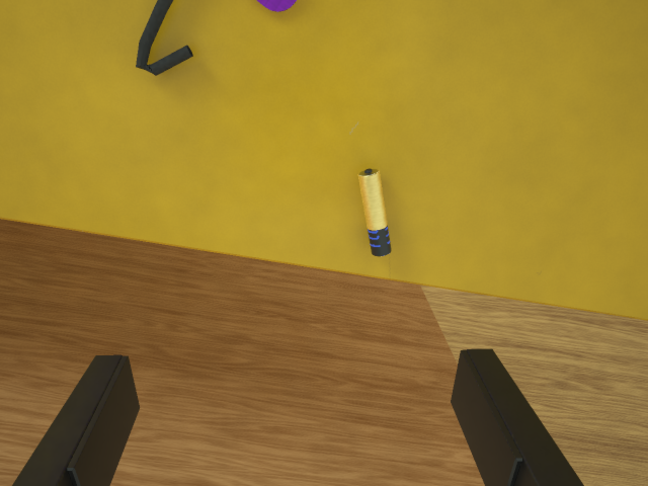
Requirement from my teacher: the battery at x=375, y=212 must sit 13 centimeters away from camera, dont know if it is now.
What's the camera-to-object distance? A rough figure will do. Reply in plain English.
22 centimeters from the camera.
